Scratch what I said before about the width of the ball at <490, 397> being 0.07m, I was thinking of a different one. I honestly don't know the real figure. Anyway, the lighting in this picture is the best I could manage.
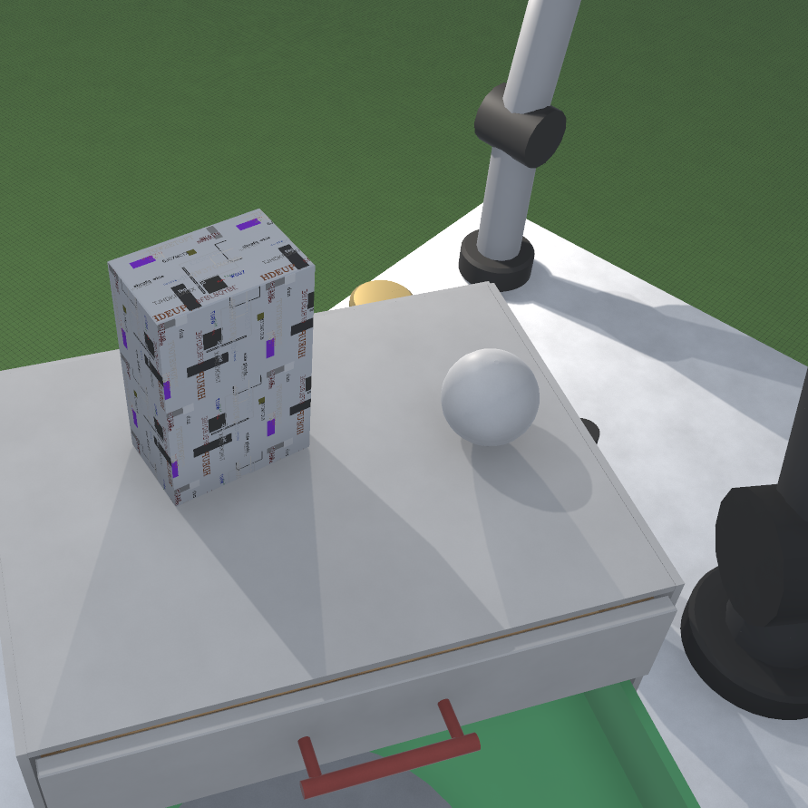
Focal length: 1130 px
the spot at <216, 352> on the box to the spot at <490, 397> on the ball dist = 0.19m
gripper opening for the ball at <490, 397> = 0.06m
